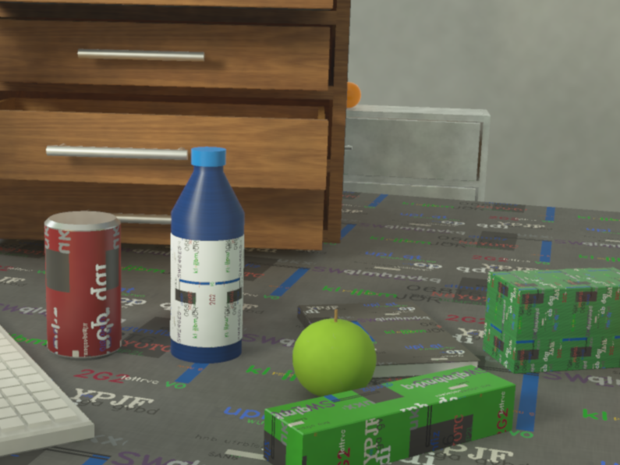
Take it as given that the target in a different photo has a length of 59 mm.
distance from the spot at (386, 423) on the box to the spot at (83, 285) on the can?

307 mm

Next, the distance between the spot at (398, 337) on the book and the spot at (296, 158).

253 mm

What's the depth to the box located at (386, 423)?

675 mm

